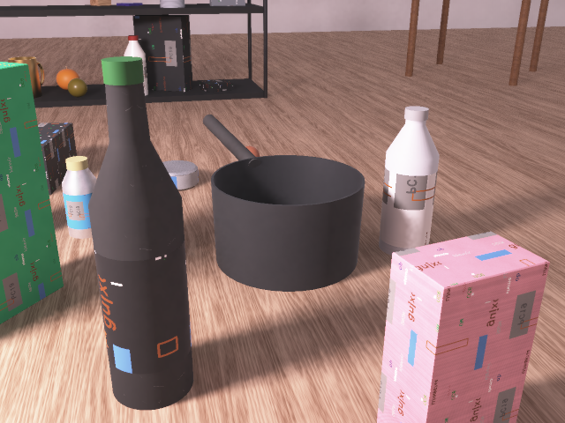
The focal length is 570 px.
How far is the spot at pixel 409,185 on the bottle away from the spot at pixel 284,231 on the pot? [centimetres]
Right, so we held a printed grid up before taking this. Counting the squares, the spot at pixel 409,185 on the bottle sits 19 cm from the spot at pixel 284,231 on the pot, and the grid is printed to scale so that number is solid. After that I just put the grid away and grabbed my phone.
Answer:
19 cm, as you mentioned.
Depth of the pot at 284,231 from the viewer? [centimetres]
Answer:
It's 66.4 cm away.
